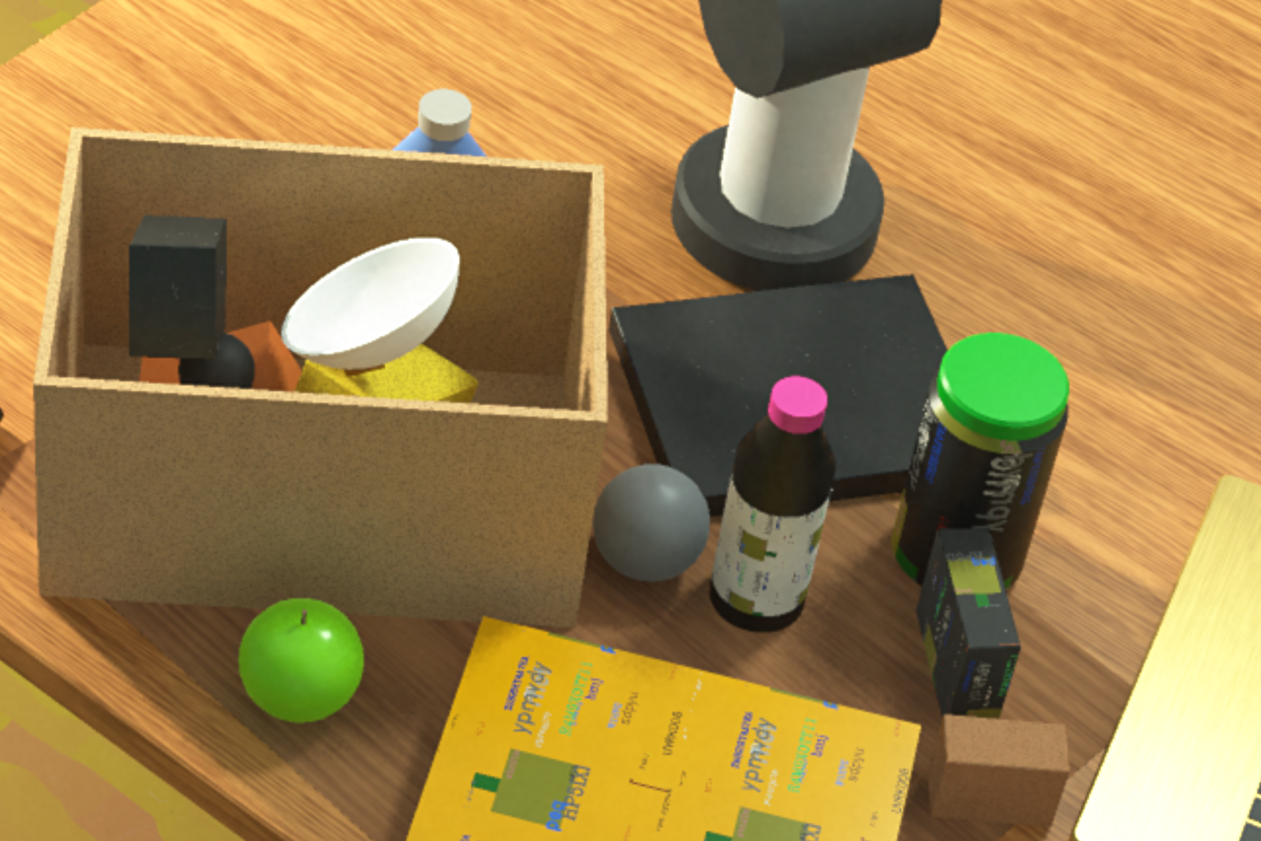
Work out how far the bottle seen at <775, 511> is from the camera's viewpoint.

1.82 m

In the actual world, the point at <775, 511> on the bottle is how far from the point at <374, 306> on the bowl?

0.25 m

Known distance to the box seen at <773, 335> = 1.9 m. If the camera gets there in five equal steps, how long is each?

0.38 m

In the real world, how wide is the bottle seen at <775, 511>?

0.05 m

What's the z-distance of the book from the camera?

1.64 m

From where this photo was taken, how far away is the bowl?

1.75 m

